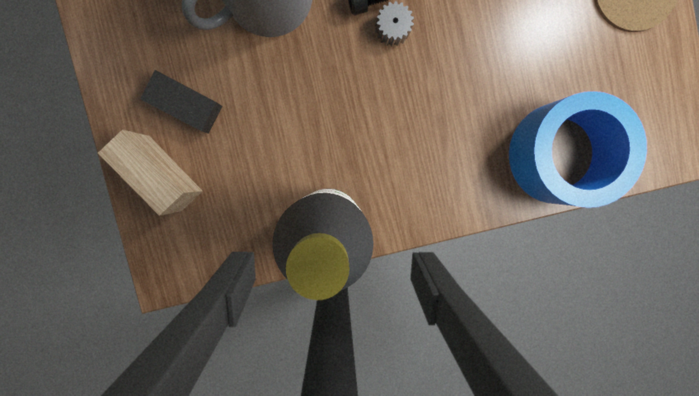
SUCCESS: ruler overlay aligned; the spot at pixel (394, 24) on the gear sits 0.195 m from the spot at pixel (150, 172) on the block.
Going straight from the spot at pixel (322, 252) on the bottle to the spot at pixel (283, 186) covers 0.152 m.
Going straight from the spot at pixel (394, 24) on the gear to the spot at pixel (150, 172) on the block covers 0.195 m.
